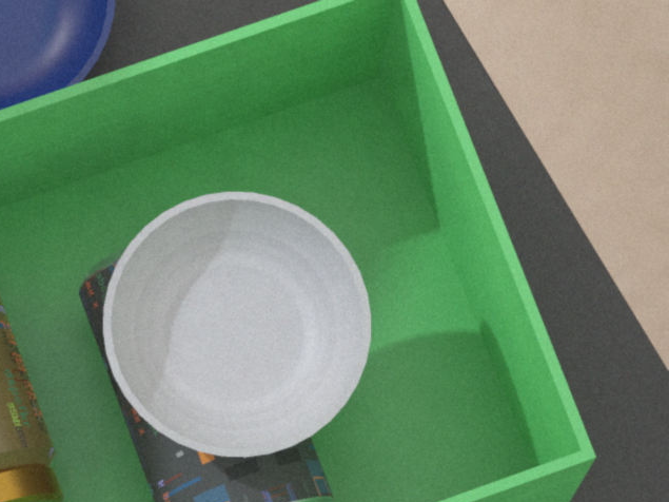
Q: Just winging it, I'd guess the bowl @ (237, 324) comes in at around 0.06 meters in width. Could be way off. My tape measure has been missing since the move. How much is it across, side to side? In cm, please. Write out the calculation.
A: Distance from the camera ≈ 135.9 cm
Endpoints: (103, 324), (370, 324)
Span in the image = 370 − 103 = 267 px
Focal length ≈ 3590 px
Real span = distance from the camera × span in the image ÷ focal length = 135.9 × 267 ÷ 3590 = 10.1 cm
